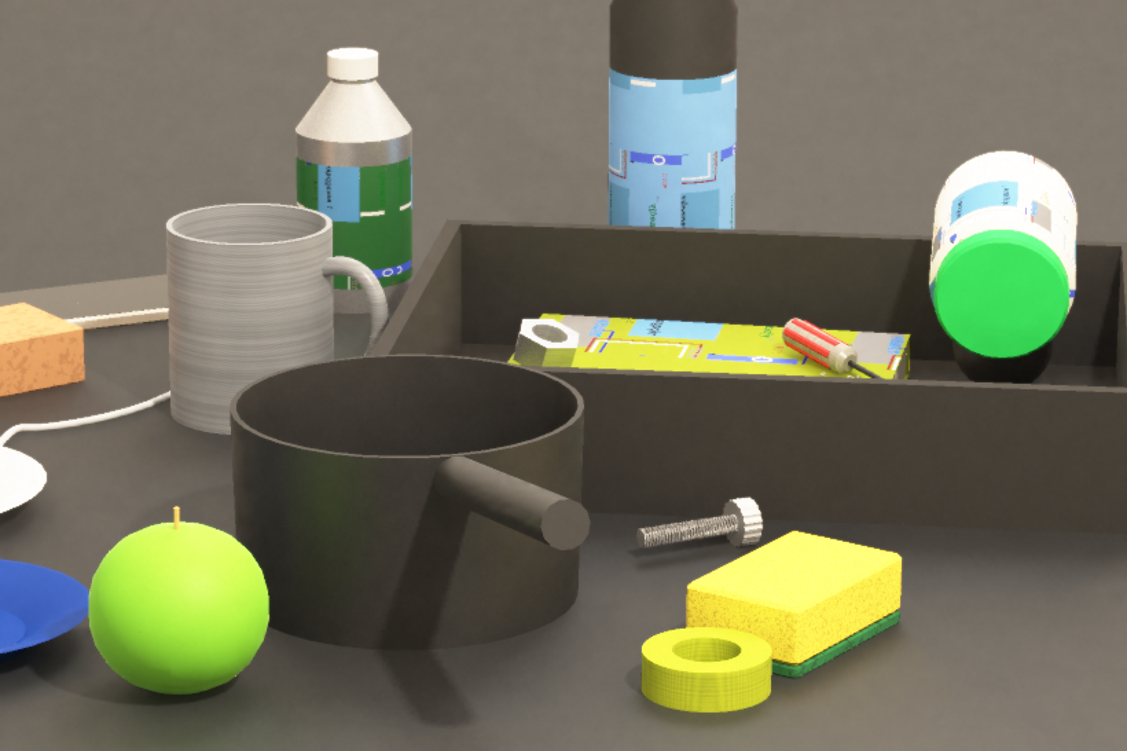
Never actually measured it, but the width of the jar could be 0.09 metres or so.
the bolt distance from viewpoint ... 2.05 metres
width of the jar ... 0.08 metres
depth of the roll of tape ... 1.83 metres
